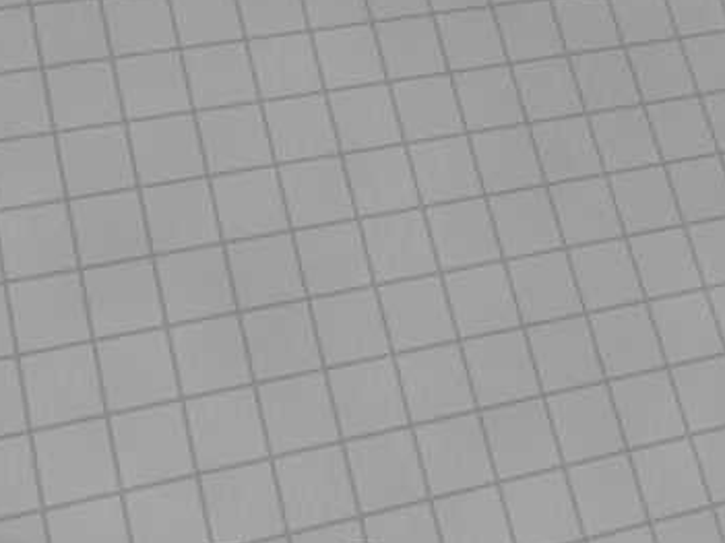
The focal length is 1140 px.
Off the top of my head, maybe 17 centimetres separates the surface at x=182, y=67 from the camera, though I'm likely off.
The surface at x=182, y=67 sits 25 centimetres from the camera.
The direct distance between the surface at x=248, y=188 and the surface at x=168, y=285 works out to 3 centimetres.
